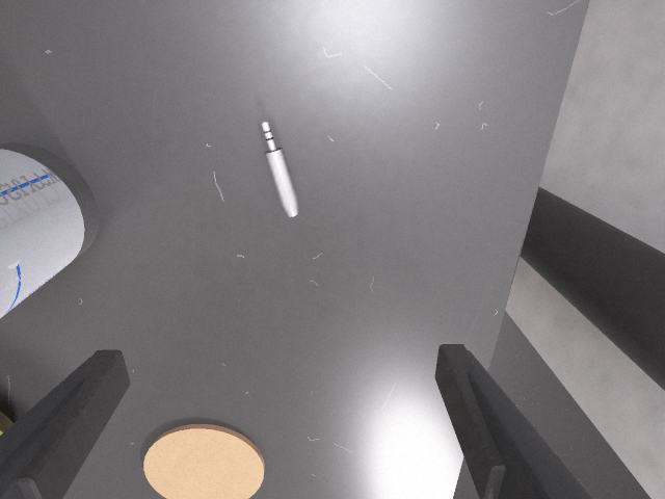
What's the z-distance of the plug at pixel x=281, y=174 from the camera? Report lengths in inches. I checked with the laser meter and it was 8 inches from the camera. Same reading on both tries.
8 inches
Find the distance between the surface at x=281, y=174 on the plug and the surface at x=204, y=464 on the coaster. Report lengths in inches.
9 inches
